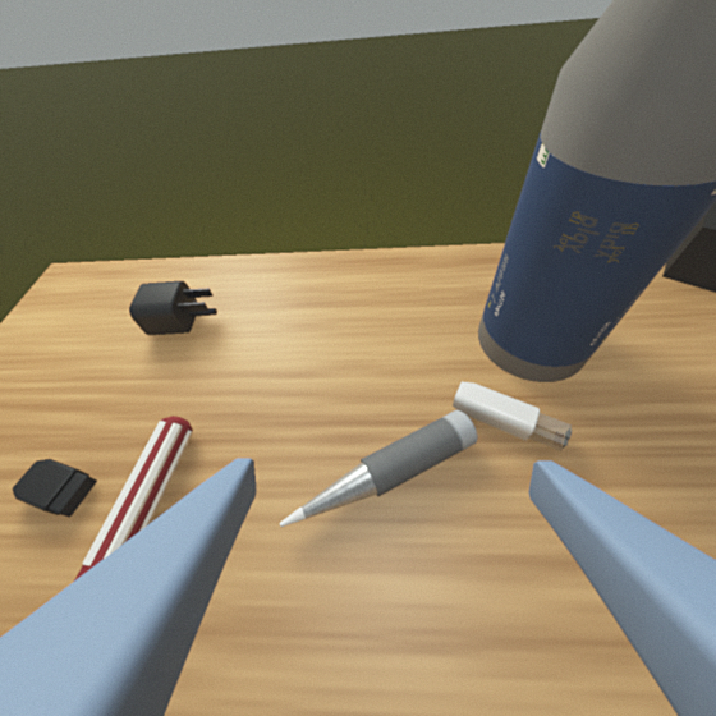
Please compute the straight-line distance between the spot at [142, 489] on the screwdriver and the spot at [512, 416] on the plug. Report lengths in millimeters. About 170 mm apart.
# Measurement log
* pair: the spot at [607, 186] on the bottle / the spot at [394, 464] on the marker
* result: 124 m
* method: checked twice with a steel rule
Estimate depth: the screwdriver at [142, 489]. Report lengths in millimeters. Depth: 151 mm.
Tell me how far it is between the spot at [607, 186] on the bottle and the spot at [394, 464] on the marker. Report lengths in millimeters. It looks closer to 124 mm, so I'd double-check that 124 m.
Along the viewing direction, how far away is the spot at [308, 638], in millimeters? I'd estimate 130 mm.
